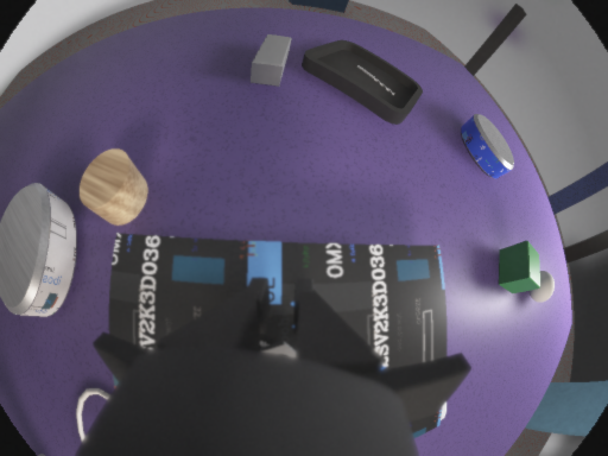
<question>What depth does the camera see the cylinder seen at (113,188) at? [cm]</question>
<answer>7.9</answer>
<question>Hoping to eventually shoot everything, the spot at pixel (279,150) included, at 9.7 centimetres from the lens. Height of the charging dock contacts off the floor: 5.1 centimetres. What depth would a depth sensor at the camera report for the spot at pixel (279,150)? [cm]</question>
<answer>13.8</answer>
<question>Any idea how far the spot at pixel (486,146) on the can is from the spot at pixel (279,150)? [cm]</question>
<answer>22.8</answer>
